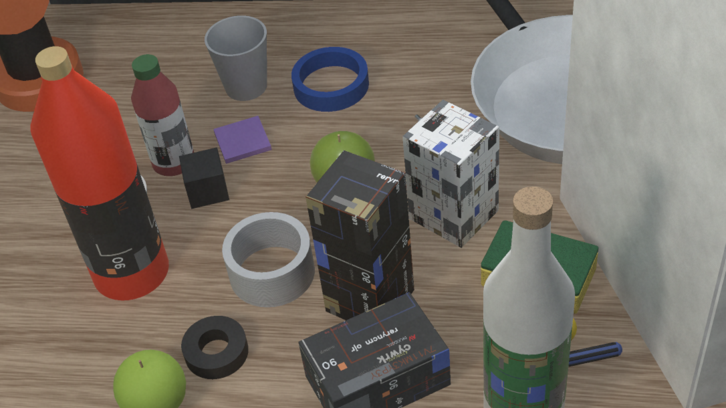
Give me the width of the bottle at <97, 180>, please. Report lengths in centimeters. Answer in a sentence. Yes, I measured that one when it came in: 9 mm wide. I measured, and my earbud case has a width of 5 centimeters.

9 mm can't be right. It looks like about 9 centimeters.

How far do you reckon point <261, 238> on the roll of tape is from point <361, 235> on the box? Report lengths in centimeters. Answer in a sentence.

It comes to 22 centimeters.

